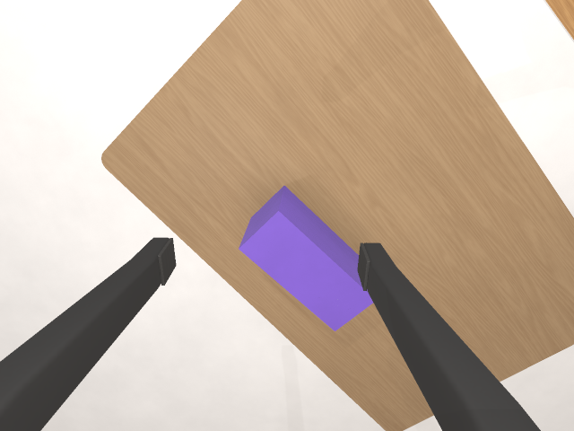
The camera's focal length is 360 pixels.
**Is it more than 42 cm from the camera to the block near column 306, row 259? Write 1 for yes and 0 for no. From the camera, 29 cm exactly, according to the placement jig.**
0

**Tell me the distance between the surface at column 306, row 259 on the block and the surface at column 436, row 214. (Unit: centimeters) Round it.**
14 cm

